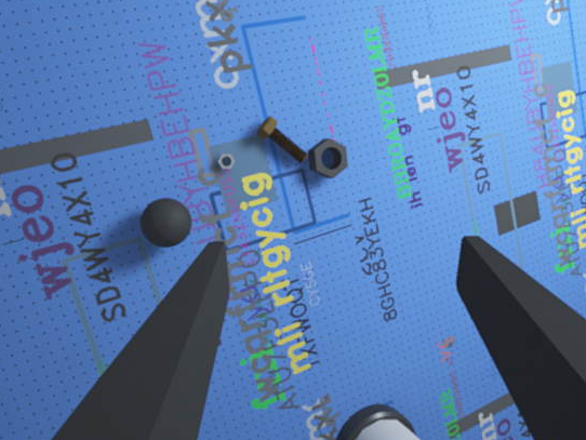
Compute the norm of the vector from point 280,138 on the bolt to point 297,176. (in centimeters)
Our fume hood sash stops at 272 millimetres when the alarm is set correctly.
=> 4.2
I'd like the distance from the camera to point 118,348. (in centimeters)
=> 38.9
